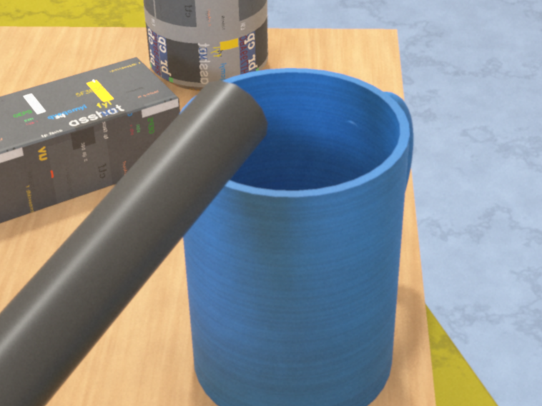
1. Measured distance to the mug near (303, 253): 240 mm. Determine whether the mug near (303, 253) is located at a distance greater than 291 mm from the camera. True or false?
false
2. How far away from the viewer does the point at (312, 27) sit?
about 1659 mm
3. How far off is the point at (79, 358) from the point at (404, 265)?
about 169 mm
